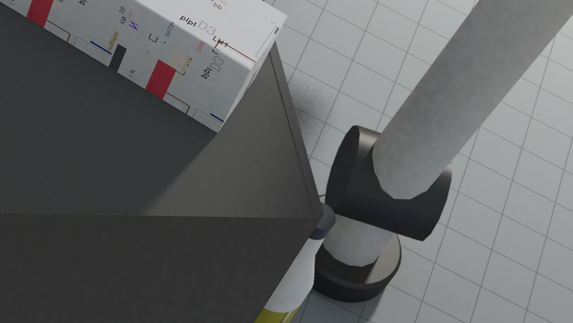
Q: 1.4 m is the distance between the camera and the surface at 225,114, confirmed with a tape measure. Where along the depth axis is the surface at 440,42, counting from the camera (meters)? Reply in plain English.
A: The range from the camera to the surface at 440,42 is 2.411 m.
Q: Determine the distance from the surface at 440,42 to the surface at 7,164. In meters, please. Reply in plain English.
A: In the real scene, the surface at 440,42 and the surface at 7,164 are separated by 1.209 m, point to point.
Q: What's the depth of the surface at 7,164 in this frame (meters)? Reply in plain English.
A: The z-distance from the camera to the surface at 7,164 is 1.315 m.
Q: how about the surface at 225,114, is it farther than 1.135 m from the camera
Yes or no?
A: yes
